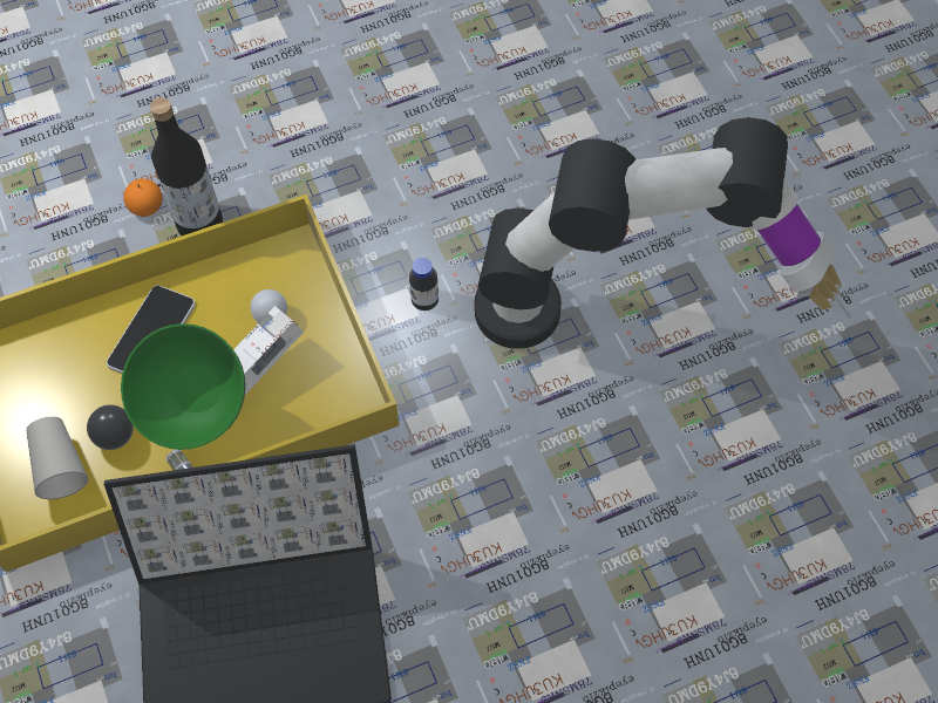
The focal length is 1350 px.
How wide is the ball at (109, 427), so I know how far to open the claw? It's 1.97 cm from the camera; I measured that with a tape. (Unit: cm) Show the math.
1.97 cm can't be right, so I'll go by the picture.
Distance ≈ 196.5 cm
Edges: (90, 437), (127, 417)
Span in the image = √((127 − 90)² + (437 − 417)²) = 42 px
Physical span = distance × span in the image ÷ focal length = 196.5 × 42 ÷ 1350 = 6.1 cm
